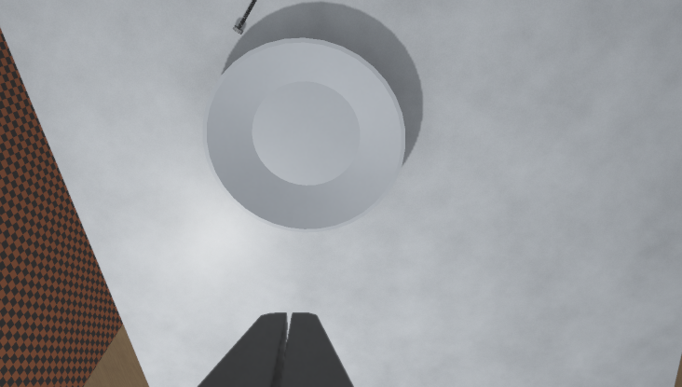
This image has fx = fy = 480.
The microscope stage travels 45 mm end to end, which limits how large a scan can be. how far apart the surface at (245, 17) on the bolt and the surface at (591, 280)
about 360 mm
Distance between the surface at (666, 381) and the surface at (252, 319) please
about 412 mm
